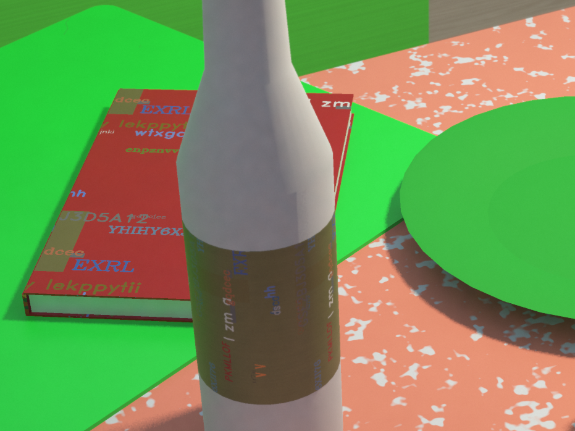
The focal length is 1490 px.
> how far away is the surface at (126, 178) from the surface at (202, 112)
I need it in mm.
Taking depth into account, the surface at (202, 112) and the surface at (126, 178) are 255 mm apart.
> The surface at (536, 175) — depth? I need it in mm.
The camera sees the surface at (536, 175) at a depth of 799 mm.
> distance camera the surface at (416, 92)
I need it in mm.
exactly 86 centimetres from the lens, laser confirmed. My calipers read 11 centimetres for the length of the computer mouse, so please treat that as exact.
Along the camera's viewing axis, the surface at (416, 92) is 860 mm out.
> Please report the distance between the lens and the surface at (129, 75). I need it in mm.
Measured from the camera, the surface at (129, 75) is 890 mm away.
